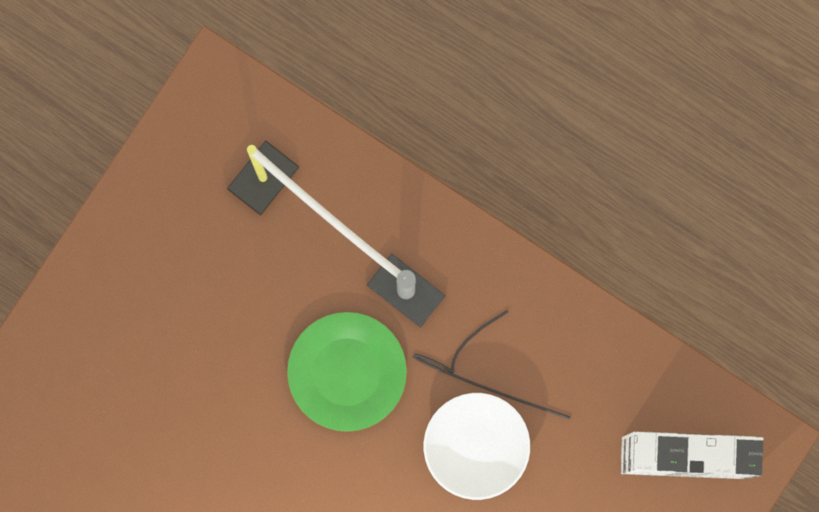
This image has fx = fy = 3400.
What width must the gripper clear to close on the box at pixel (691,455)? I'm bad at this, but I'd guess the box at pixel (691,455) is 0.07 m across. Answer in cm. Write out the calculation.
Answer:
Distance from the camera ≈ 502.1 cm
Edges: (691, 476), (693, 434)
Apparent span = √((693 − 691)² + (476 − 434)²) = 42 px
Actual span = distance from the camera × apparent span / focal length = 502.1 × 42 / 3400 = 6.2 cm
